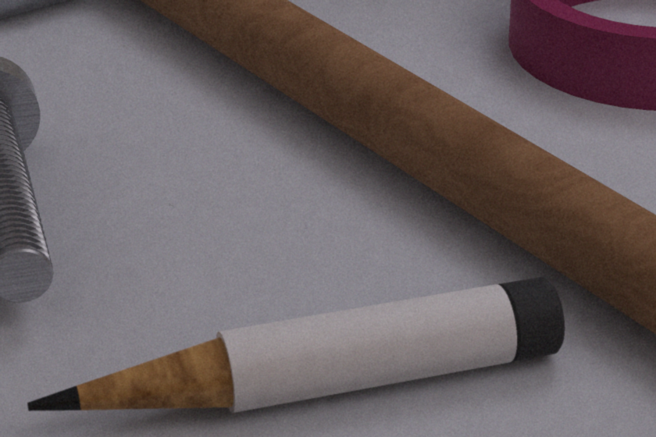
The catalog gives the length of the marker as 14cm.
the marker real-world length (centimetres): 14
